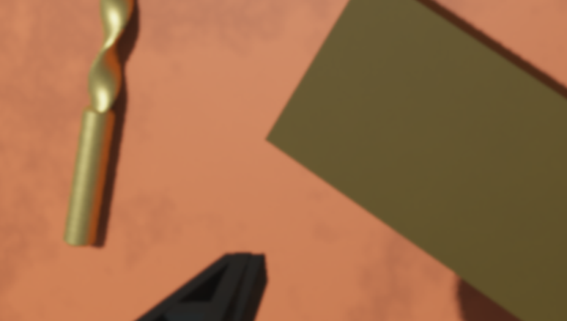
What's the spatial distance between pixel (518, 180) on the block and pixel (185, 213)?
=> 8.4 centimeters
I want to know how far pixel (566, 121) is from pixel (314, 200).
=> 6.4 centimeters
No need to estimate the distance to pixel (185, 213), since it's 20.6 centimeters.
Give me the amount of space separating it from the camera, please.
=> 20.6 centimeters
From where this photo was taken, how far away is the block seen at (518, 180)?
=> 15.5 centimeters
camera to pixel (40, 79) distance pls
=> 21.5 centimeters
